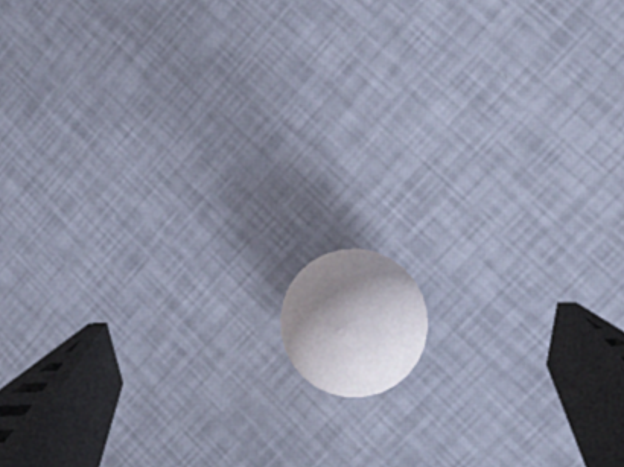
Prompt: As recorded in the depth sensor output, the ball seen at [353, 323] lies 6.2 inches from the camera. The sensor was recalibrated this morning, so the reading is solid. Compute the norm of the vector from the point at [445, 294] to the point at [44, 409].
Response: 5 inches

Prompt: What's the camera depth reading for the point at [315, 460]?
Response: 8 inches

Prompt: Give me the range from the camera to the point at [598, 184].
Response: 7.3 inches

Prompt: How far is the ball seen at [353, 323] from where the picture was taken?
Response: 6.2 inches

